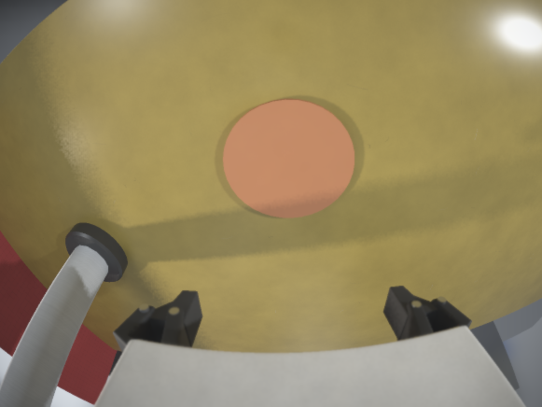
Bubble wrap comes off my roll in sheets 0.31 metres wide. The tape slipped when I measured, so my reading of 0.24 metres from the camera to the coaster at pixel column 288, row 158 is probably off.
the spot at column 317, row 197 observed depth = 0.21 metres
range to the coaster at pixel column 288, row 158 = 0.19 metres
